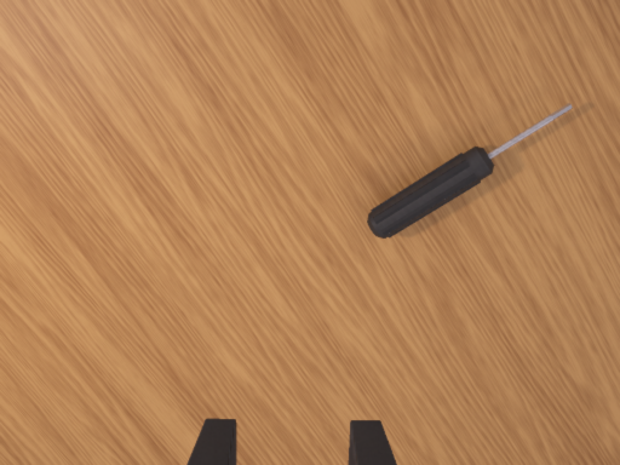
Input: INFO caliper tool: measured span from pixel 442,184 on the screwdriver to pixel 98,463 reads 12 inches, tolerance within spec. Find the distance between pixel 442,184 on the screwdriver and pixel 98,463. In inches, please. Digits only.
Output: 12
